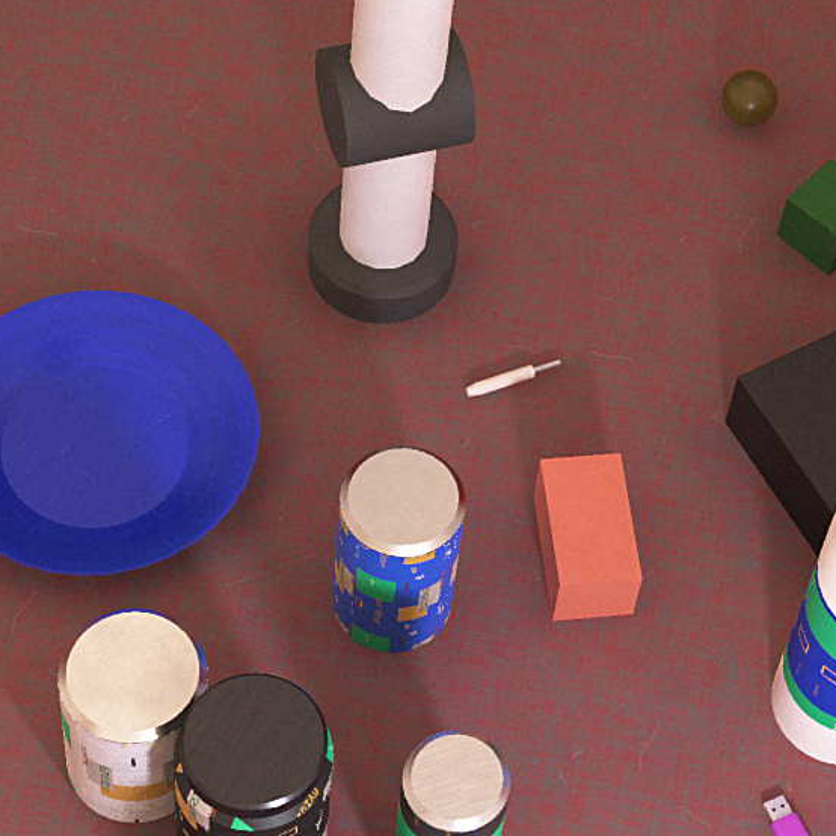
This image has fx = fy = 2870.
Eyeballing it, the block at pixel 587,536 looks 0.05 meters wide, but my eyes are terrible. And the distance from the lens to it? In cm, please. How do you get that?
True span ≈ 5.2 cm
Edges: (540, 543), (633, 529)
Apparent span = √((633 − 540)² + (543 − 529)²) = 94 px
Depth = focal length × true span / apparent span = 2870 × 5.2 / 94 = 158.8 cm
